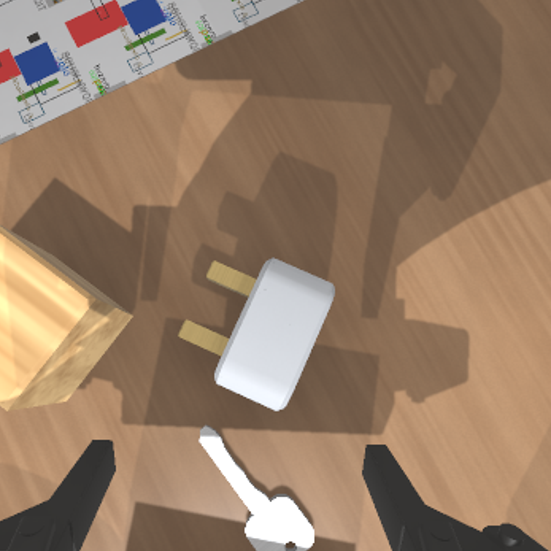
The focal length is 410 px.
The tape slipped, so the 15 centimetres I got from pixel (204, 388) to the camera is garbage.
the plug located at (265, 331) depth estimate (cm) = 12.4
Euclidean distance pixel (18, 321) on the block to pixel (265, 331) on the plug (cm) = 7
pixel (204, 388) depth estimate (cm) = 14.1
